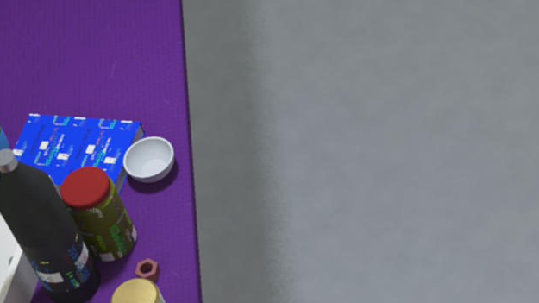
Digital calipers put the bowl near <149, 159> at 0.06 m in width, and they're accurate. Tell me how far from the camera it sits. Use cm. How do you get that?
Actual size ≈ 6.0 cm (as stated)
Edges: (123, 159), (173, 159)
Size in pixels = 173 - 123 = 50 px
Focal length ≈ 1470 px
Depth = focal length × actual size / size in pixels = 1470 × 6.0 / 50 = 176.4 cm
